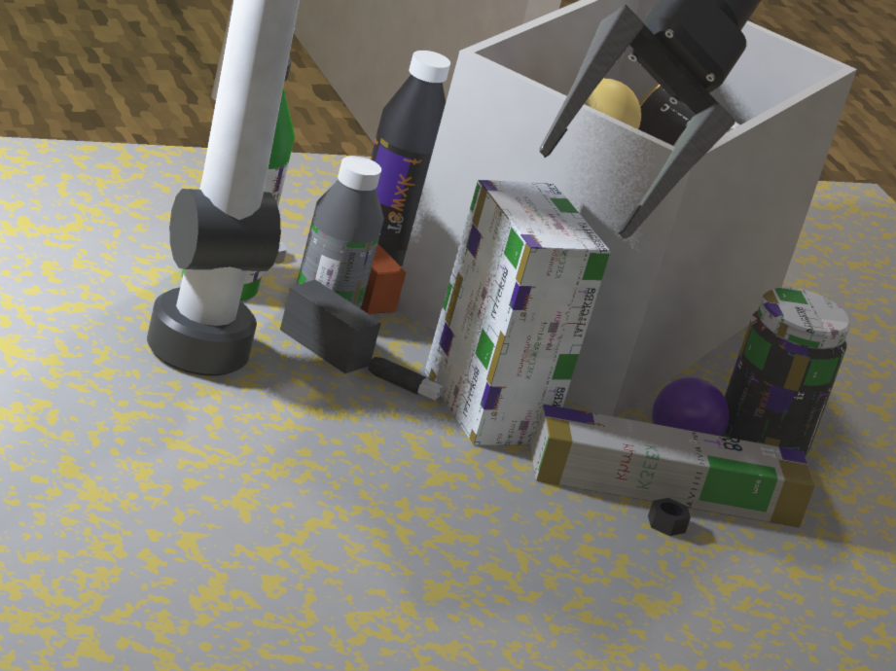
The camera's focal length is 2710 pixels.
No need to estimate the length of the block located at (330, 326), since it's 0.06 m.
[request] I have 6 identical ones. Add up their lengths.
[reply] Going by the figure you gave, it's 0.36 m.
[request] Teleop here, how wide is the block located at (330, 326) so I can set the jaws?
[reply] 0.04 m wide.
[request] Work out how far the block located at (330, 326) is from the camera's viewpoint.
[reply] 1.58 m from the camera.
